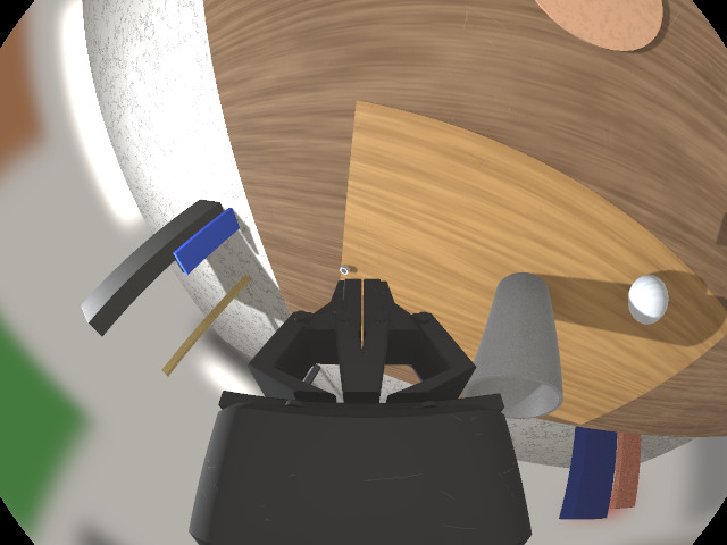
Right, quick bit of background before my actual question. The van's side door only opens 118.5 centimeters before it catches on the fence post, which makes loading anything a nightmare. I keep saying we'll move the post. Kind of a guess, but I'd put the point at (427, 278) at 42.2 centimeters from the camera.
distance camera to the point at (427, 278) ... 25.1 centimeters
